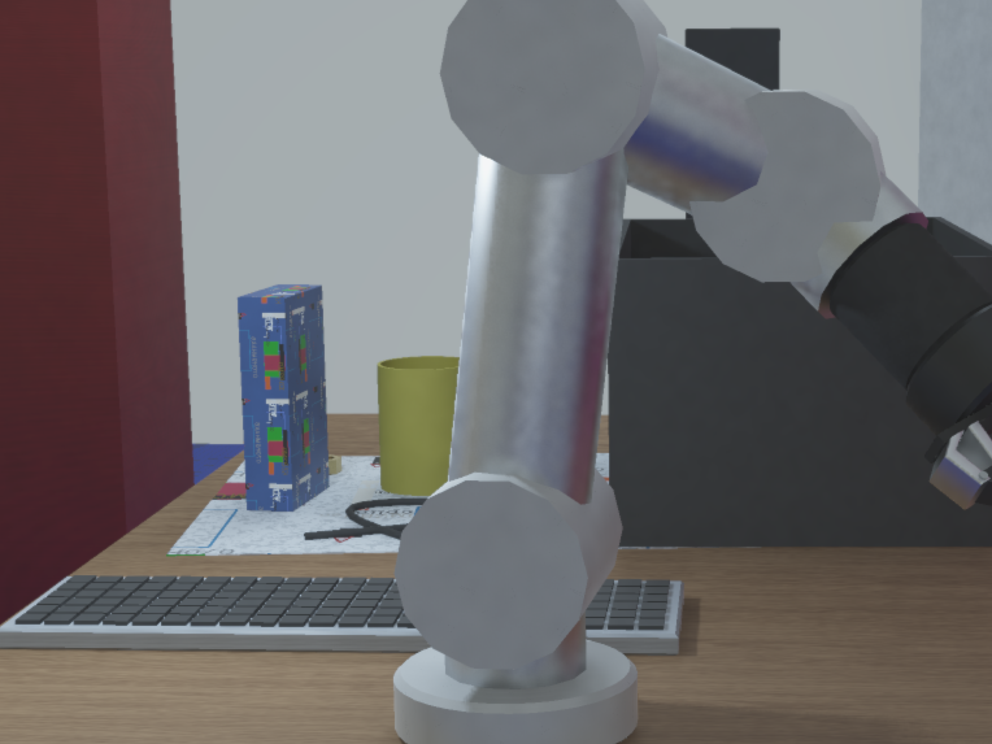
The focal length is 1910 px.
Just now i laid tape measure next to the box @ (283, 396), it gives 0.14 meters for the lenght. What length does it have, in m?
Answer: 0.14 meters.
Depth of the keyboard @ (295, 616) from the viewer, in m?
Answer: 0.91 meters.
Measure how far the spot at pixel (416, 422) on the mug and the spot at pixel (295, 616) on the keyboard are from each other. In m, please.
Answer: 0.32 meters.
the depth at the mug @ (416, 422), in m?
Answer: 1.22 meters.
